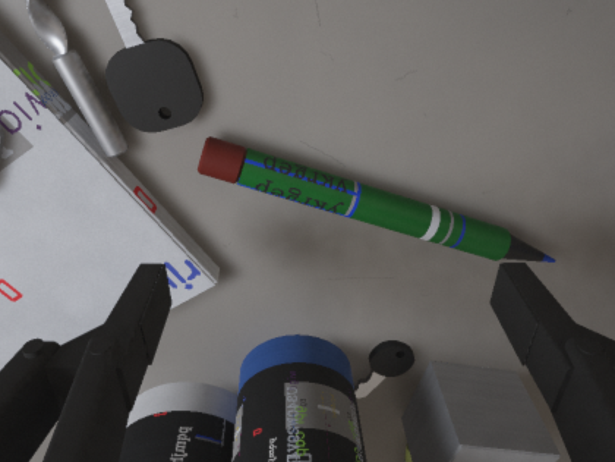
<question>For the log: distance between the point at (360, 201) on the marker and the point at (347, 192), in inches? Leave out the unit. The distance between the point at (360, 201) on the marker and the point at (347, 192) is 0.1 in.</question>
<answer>0.1</answer>
